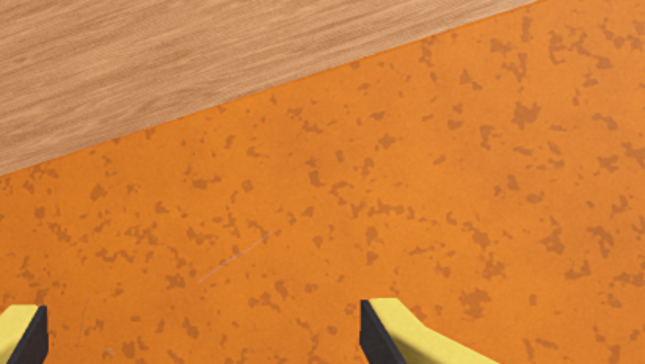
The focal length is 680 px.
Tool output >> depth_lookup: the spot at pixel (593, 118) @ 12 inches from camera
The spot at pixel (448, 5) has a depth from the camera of 45.7 inches.
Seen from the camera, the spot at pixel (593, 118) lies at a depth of 12 inches.
